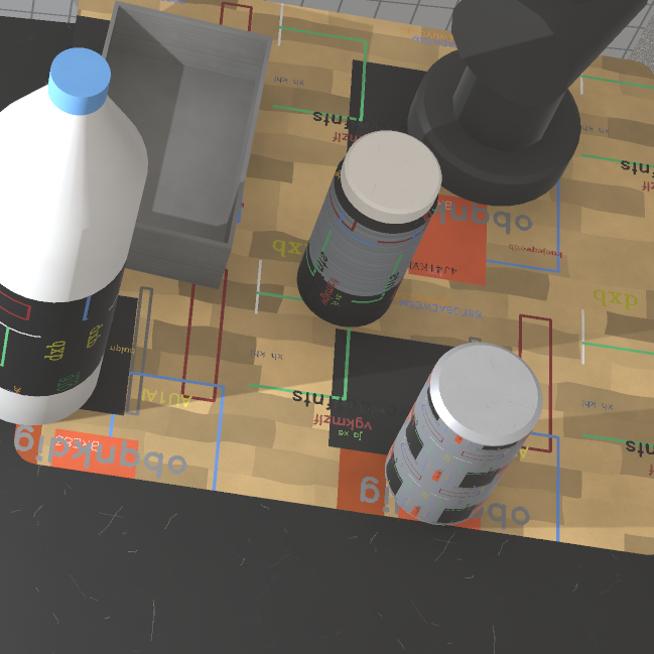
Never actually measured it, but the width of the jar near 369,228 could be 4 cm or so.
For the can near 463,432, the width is 6 cm.
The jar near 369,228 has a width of 6 cm.
